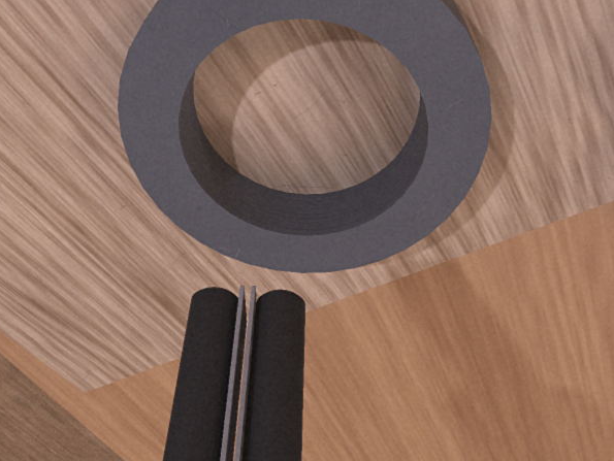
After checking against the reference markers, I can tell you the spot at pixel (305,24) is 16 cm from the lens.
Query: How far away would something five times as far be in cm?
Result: 80 cm
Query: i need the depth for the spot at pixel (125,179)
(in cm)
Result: 19.7 cm
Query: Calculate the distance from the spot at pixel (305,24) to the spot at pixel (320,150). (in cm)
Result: 4 cm
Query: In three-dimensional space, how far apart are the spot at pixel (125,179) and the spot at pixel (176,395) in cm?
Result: 11.5 cm
